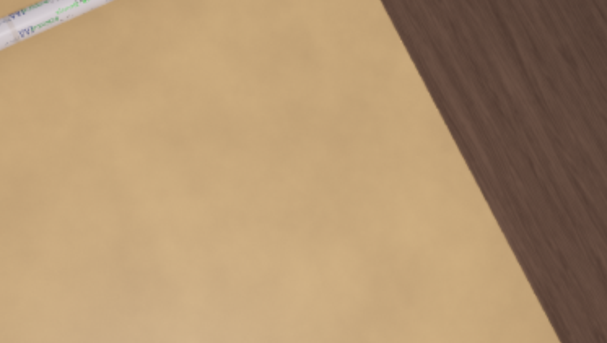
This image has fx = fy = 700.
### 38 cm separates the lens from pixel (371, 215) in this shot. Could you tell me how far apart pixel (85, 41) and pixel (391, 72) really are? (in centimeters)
Straight line: 16.9 cm.

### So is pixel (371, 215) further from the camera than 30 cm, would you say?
yes

